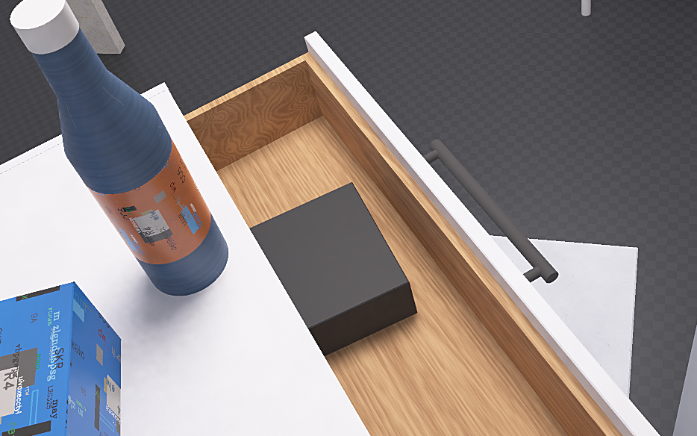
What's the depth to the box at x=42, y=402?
That's 0.481 meters.
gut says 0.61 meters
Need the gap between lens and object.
The box at x=42, y=402 sits about 0.481 meters away.
